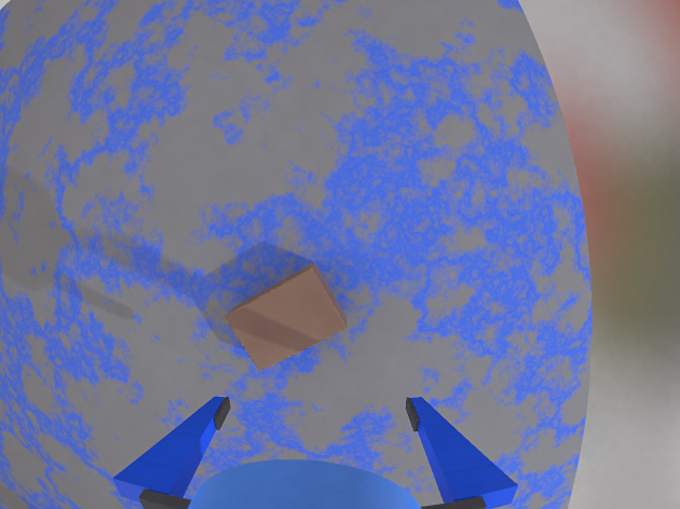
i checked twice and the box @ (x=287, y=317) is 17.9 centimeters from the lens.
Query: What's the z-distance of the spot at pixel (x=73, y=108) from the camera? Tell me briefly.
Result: The depth is 17.9 centimeters.
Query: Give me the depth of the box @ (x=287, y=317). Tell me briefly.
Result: From what you told me, 17.9 centimeters.
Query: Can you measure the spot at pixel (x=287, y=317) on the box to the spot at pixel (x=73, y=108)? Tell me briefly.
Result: Straight line: 22.6 centimeters.
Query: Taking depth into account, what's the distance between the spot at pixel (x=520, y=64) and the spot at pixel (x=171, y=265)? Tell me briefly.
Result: 27 centimeters
